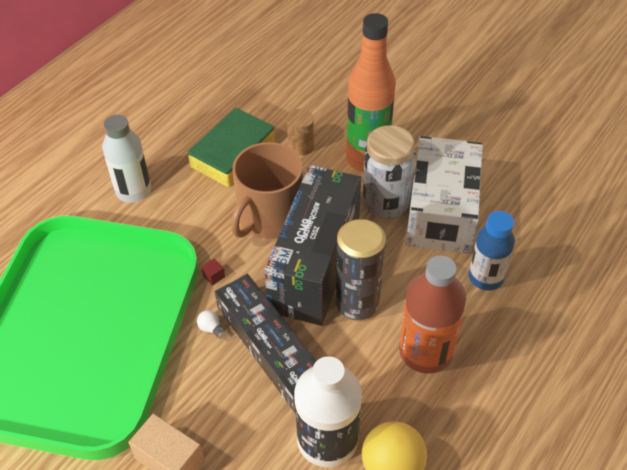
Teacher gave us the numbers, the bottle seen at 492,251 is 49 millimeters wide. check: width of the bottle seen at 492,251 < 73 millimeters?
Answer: Yes.
